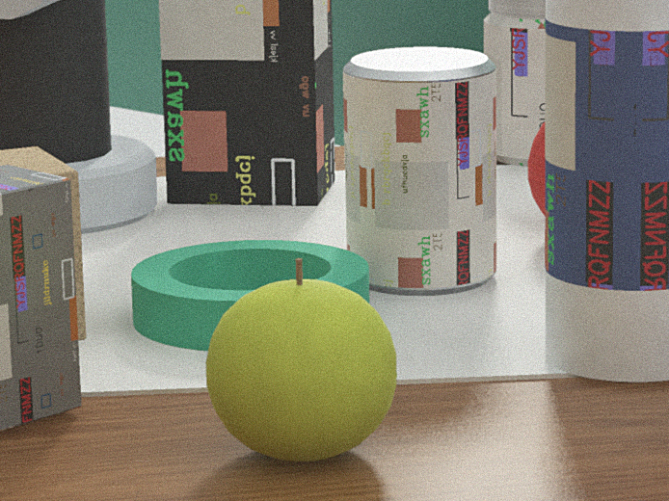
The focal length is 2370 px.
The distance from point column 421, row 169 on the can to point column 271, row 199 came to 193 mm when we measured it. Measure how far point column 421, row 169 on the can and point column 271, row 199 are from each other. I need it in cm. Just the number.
19.3

